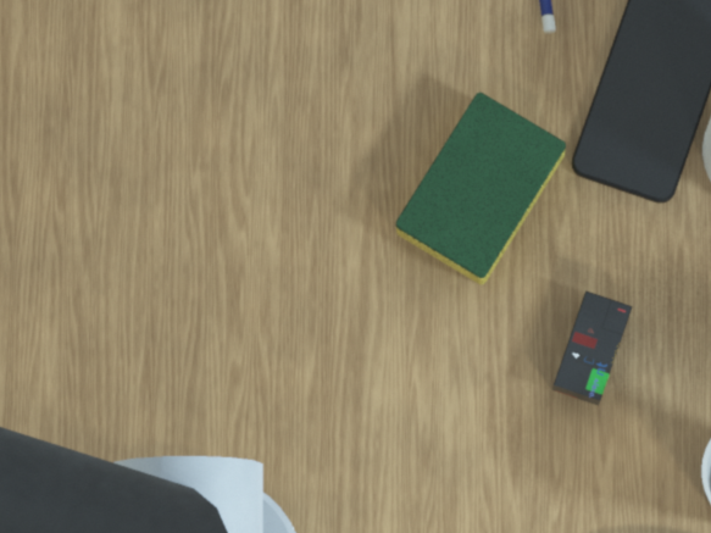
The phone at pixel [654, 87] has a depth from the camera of 2 m.
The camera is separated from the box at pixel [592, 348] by 1.9 m.
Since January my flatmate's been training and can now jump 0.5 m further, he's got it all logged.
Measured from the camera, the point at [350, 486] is 1.9 m away.
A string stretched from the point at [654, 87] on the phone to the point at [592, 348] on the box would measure 0.2 m.
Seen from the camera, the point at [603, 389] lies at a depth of 1.9 m.
